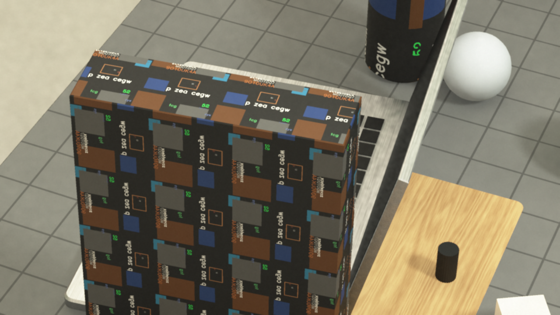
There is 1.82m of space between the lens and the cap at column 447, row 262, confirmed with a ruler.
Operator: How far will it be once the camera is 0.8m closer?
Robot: 1.02m.
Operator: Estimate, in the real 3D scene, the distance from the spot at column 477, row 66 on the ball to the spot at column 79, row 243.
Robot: ~0.51m.
